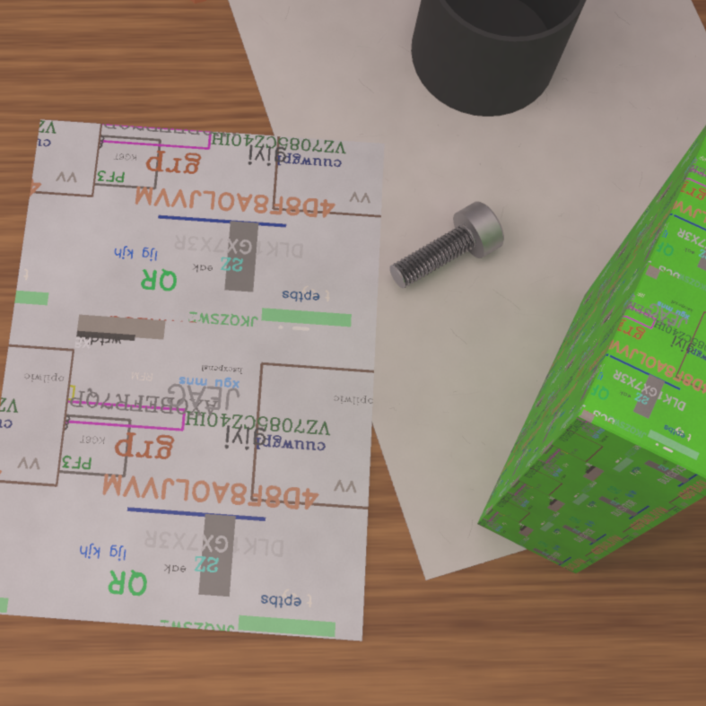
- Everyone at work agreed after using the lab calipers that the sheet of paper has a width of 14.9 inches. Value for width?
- From what you told me, 14.9 inches.
